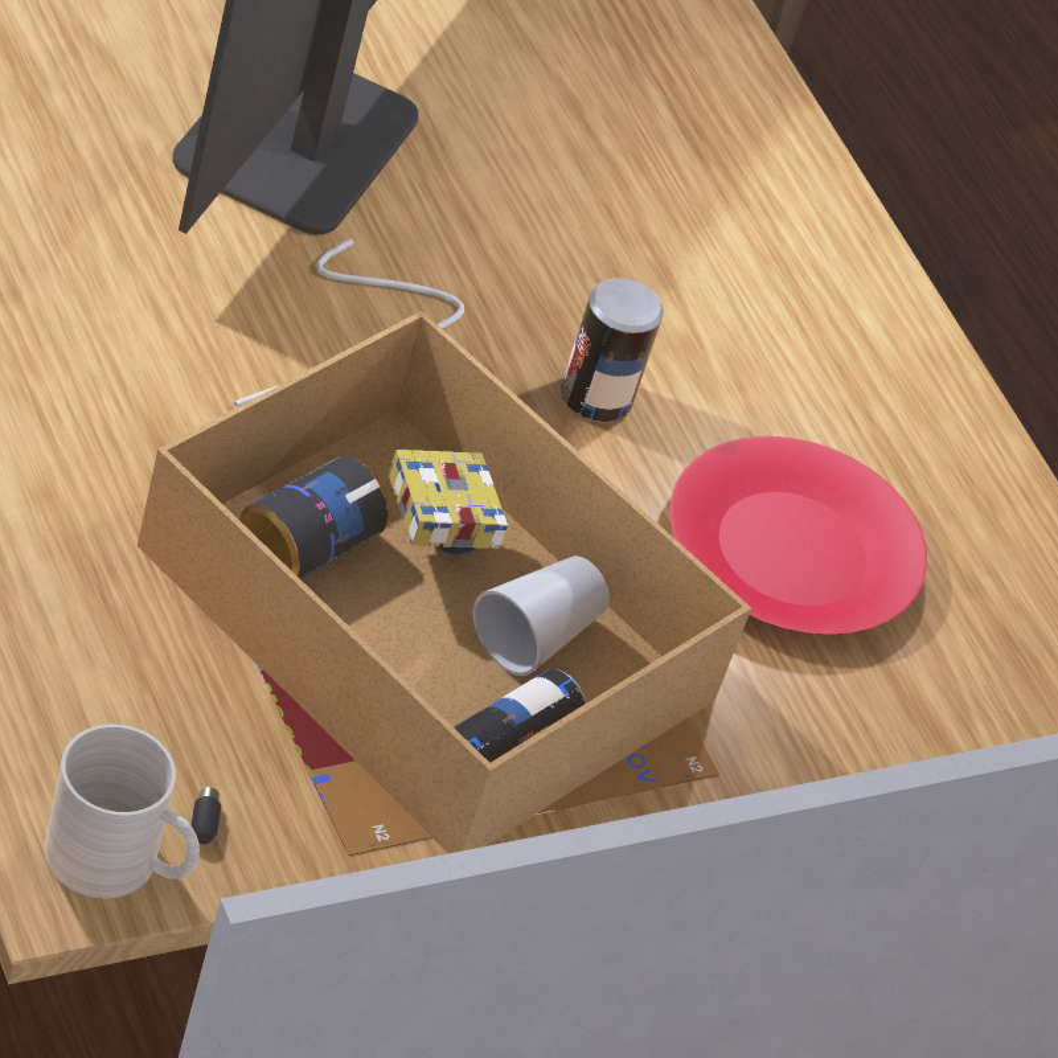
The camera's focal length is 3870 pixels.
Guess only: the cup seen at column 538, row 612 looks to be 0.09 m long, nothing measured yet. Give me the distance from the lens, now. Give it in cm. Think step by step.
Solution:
Physical size ≈ 11.2 cm
Edges: (482, 642), (607, 592)
Apparent size = √((607 − 482)² + (642 − 592)²) = 135 px
Depth = focal length × physical size / apparent size = 3870 × 11.2 / 135 = 321.1 cm
